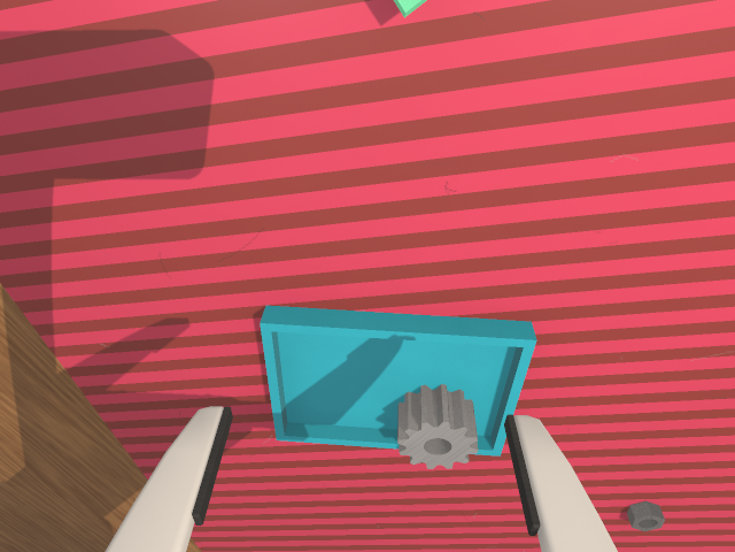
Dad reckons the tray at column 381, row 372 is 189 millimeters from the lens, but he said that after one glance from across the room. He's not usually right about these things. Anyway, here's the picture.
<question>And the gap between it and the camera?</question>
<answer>~233 millimeters</answer>
